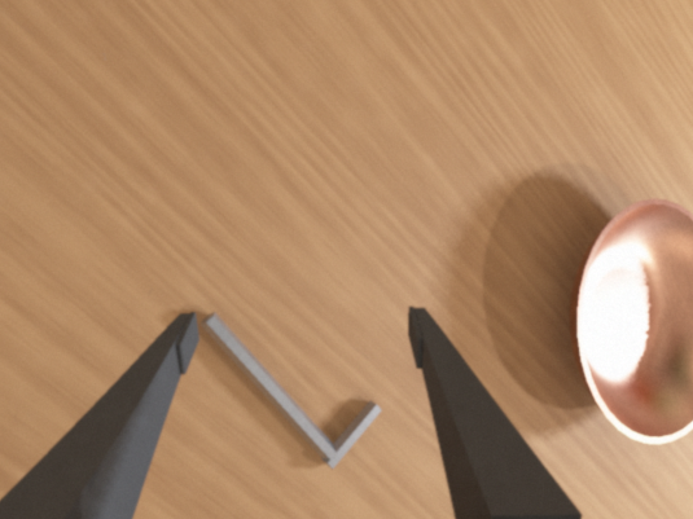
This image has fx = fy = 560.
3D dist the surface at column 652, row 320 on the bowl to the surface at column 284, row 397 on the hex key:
24 centimeters
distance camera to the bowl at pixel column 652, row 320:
35 centimeters
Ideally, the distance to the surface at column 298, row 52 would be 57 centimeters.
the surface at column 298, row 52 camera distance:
24 centimeters
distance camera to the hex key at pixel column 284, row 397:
23 centimeters
